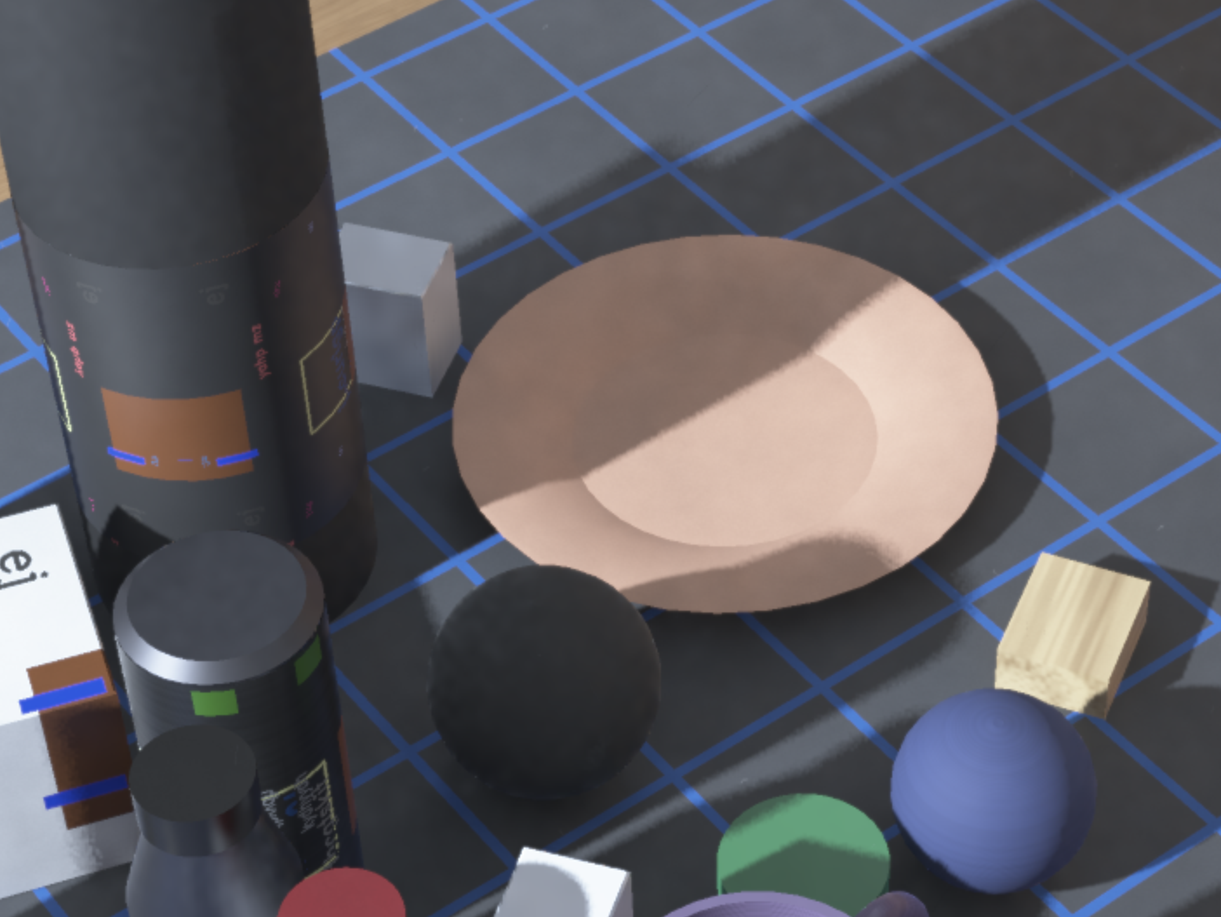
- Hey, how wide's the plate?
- 0.171 metres
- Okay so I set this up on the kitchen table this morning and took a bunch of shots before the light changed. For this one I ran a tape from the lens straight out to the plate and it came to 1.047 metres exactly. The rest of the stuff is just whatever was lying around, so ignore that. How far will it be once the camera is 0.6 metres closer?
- 0.447 metres
